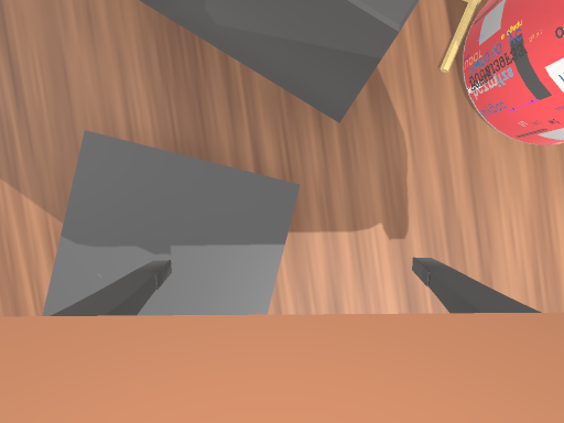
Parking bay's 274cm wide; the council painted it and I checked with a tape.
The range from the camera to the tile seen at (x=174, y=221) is 16cm.
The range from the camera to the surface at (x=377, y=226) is 16cm.
